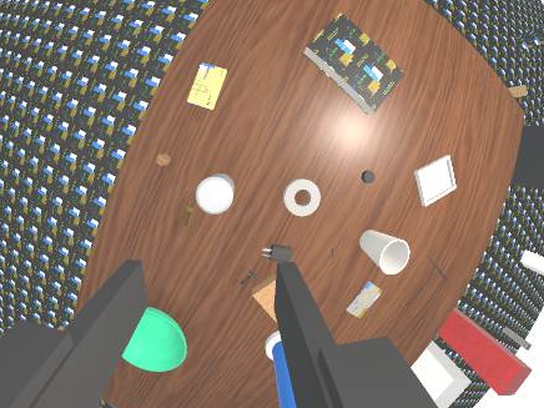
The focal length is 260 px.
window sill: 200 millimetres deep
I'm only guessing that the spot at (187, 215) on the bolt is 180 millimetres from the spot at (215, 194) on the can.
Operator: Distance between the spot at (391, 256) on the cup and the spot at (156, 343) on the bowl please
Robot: I get 557 millimetres.
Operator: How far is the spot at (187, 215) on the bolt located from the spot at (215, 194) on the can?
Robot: Roughly 149 millimetres in a straight line.
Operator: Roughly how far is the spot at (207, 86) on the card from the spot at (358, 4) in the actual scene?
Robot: It's about 405 millimetres.
